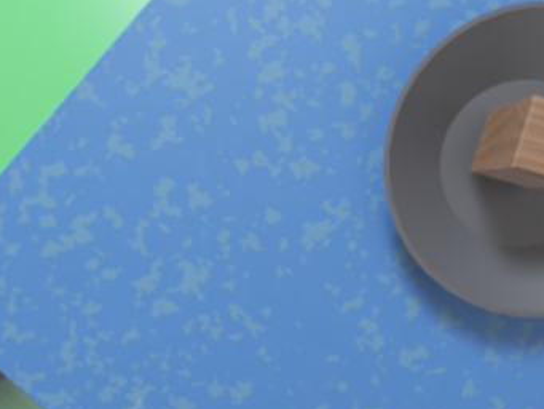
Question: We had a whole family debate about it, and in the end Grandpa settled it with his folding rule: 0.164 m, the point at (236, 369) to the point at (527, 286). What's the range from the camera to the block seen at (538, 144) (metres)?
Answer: 0.228

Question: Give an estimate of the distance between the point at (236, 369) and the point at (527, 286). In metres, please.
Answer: 0.164

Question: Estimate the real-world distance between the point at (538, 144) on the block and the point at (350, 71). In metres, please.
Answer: 0.103

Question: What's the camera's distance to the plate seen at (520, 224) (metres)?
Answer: 0.279

